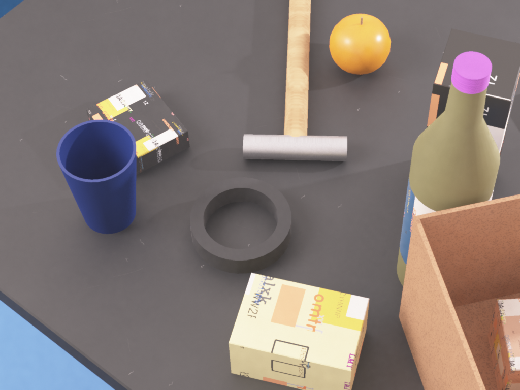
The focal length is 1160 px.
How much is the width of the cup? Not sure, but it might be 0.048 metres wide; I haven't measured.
About 0.07 metres

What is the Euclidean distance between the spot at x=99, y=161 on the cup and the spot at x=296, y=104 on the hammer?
About 0.226 metres

